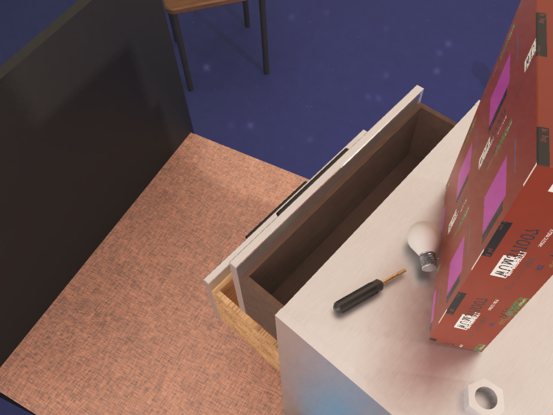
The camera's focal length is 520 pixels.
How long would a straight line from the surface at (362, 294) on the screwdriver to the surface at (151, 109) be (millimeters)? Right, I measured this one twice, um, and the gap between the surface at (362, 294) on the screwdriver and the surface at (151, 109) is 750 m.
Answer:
That 750 m doesn't fit this picture. I'd estimate 751 mm.
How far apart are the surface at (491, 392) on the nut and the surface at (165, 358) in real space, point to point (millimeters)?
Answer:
Somewhere around 673 mm.
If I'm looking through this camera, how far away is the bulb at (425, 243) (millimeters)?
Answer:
It's roughly 561 mm from the lens.
